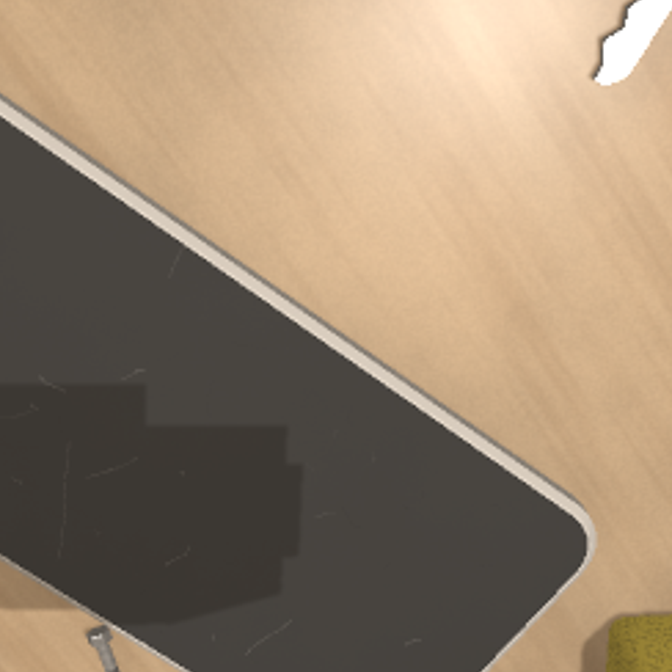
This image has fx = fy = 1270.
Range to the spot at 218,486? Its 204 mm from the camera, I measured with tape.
204 mm
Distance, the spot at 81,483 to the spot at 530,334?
75 mm
